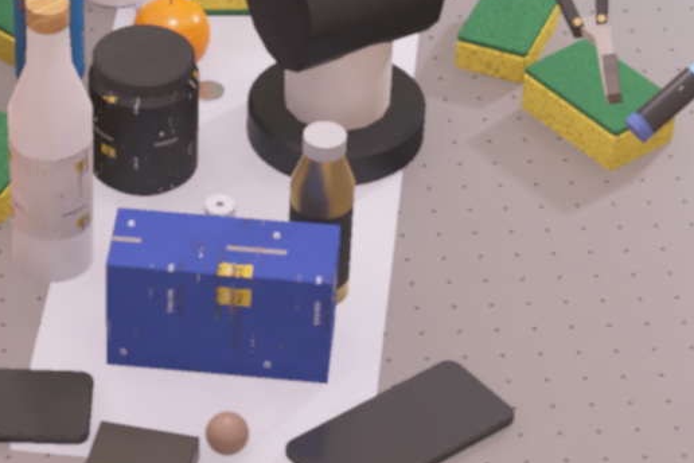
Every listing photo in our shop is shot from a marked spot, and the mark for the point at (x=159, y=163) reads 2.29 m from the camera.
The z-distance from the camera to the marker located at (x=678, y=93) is 1.92 m.
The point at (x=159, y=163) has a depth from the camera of 2.29 m.
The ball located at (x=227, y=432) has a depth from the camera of 2.08 m.
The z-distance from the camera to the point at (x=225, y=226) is 2.14 m.
